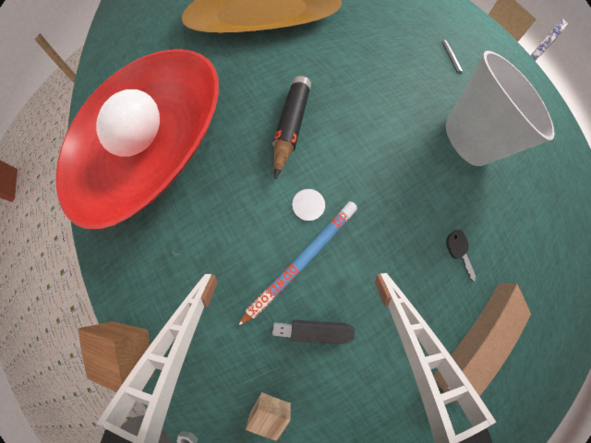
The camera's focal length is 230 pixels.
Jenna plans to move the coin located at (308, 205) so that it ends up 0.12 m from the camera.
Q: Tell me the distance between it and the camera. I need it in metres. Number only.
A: 0.16
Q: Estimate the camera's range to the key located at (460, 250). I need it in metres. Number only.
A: 0.15
